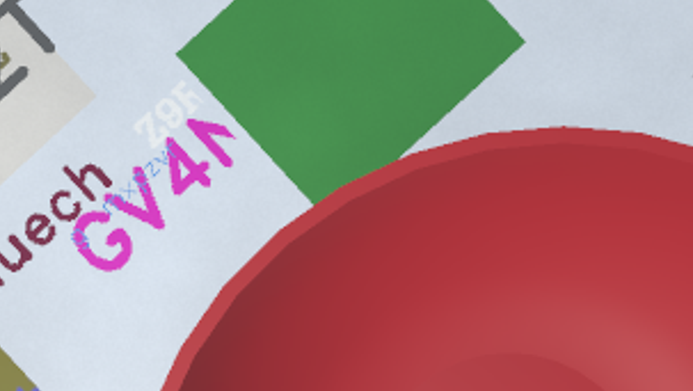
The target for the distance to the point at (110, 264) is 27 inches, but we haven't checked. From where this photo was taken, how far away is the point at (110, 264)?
approximately 8.5 inches
